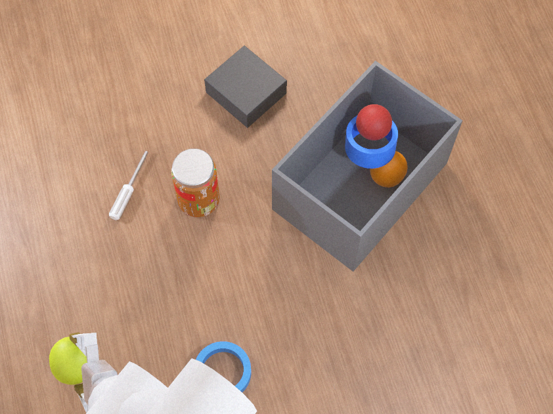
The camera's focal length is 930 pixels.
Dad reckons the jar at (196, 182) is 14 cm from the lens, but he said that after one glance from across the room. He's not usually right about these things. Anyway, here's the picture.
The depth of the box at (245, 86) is 186 cm.
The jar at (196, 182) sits 167 cm from the camera.
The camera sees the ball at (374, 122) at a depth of 169 cm.
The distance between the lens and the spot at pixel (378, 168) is 177 cm.
